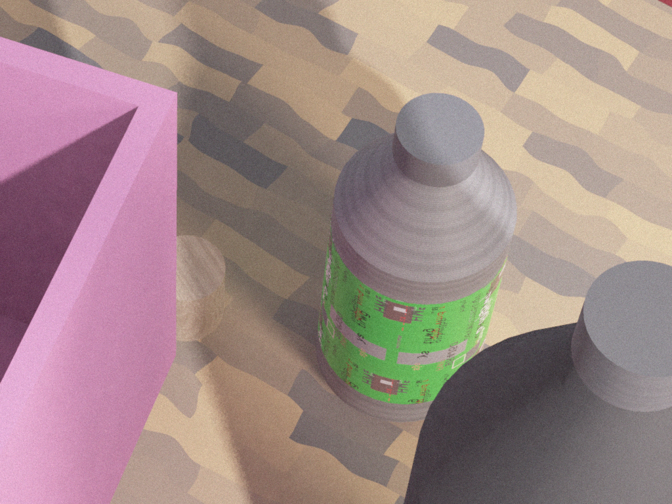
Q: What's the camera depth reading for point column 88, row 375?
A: ~64.1 cm
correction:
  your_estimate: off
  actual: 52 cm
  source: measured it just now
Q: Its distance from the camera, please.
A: 52 cm
